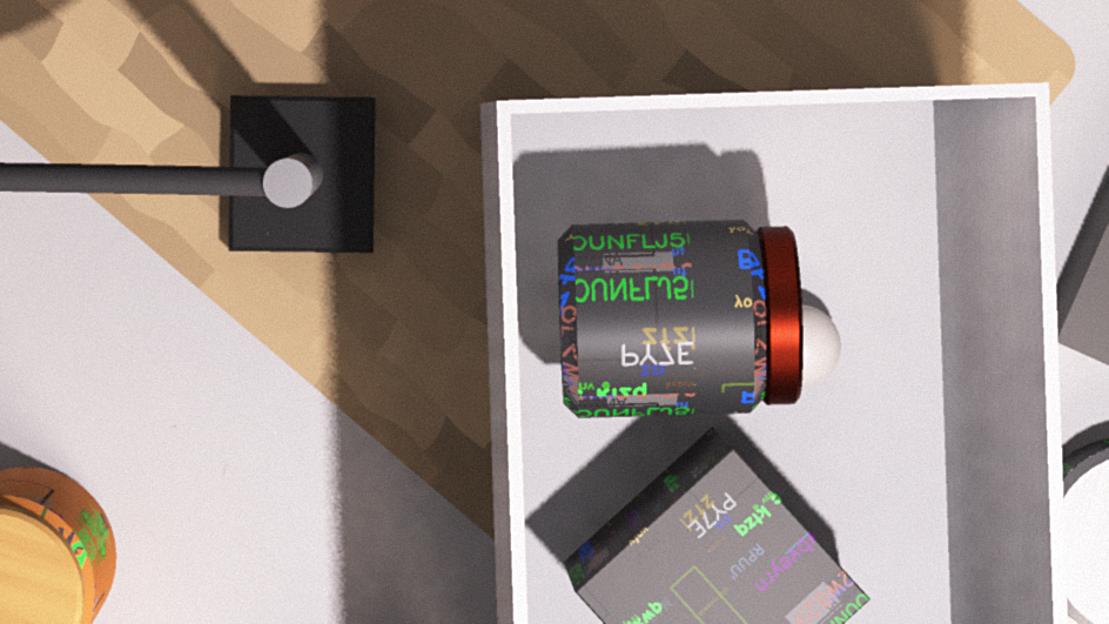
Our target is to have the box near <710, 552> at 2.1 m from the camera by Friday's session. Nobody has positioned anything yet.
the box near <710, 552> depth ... 1.3 m
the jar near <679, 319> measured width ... 0.1 m
